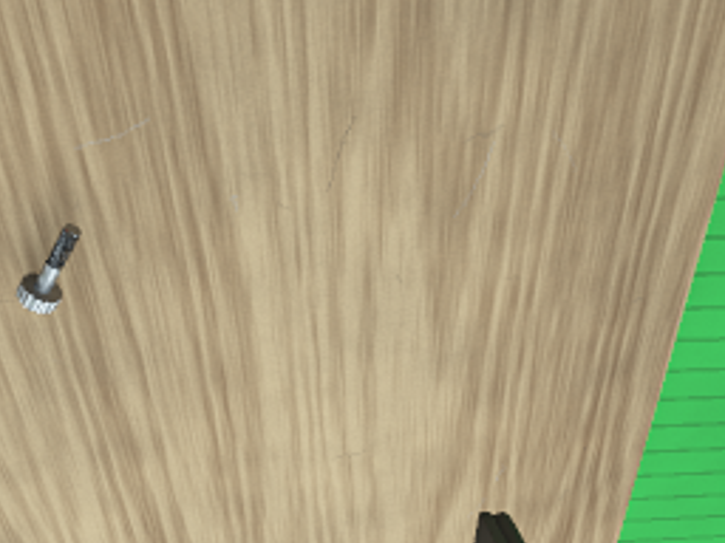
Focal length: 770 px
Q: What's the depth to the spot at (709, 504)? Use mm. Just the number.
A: 279
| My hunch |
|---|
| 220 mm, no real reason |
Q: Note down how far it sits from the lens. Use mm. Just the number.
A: 279
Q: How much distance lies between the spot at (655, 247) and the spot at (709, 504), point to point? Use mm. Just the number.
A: 118
